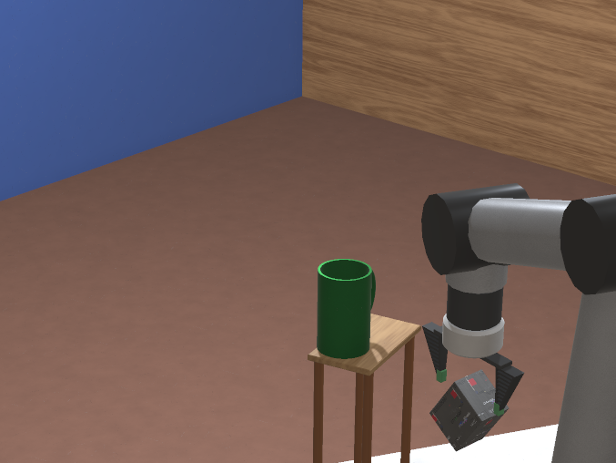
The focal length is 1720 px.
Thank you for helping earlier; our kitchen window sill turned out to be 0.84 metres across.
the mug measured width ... 0.06 metres
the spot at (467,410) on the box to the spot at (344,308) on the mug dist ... 0.26 metres
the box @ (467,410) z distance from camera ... 2.21 metres
